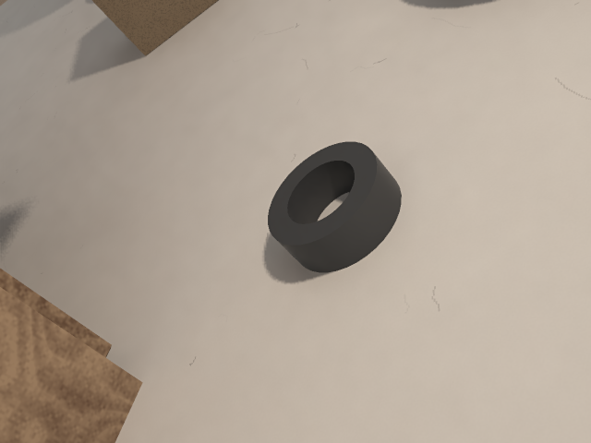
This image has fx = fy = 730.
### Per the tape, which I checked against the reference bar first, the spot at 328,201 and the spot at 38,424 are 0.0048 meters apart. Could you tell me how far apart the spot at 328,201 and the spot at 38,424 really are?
0.0048 meters can't be right. It looks like about 0.145 meters.

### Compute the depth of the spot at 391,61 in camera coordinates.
0.353 meters.

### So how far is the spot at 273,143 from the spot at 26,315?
0.152 meters.

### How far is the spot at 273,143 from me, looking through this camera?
0.372 meters.

